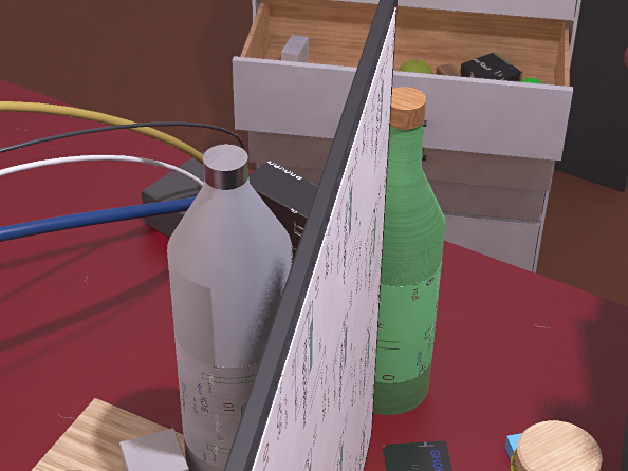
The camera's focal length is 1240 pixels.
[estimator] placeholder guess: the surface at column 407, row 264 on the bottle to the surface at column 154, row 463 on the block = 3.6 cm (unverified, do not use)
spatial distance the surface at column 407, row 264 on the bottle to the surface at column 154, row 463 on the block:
25.1 cm
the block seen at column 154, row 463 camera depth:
96.7 cm
